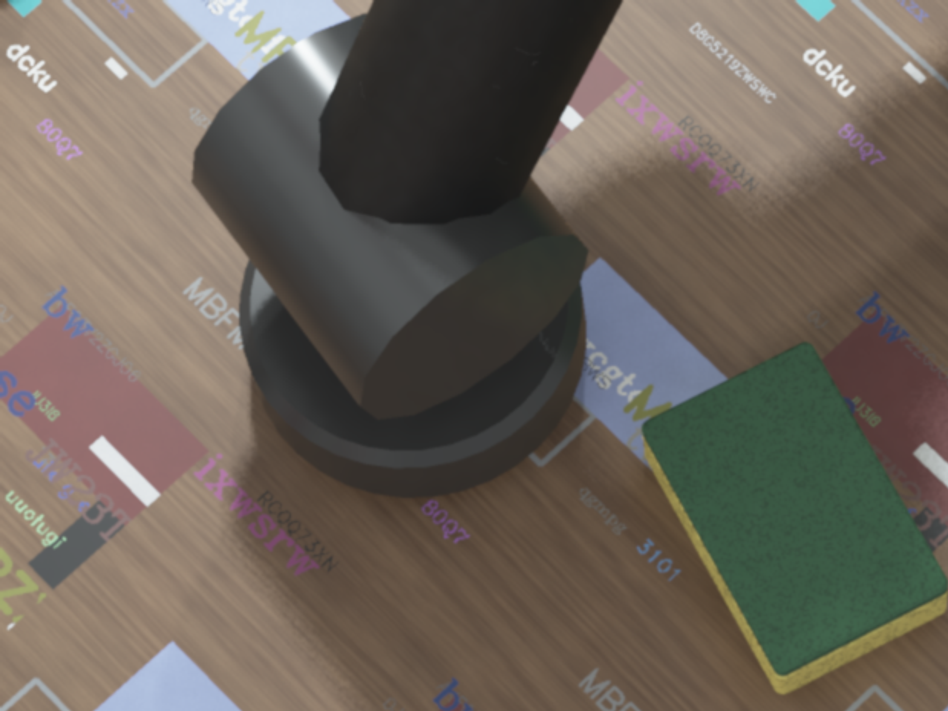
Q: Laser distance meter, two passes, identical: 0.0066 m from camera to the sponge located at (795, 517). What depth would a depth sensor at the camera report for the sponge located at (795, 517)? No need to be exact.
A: 0.0066 m can't be right. It looks like about 1.3 m.
